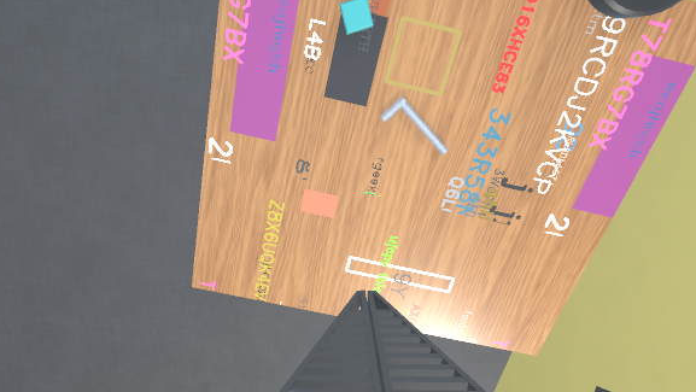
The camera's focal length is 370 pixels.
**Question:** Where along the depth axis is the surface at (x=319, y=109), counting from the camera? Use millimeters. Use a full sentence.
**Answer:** Along the camera's viewing axis, the surface at (x=319, y=109) is 338 millimeters out.

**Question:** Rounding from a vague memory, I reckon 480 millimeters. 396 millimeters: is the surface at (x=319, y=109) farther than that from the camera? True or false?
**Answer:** false

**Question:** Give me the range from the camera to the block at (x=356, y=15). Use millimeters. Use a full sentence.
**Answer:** The distance between the lens and the block at (x=356, y=15) is 293 millimeters.

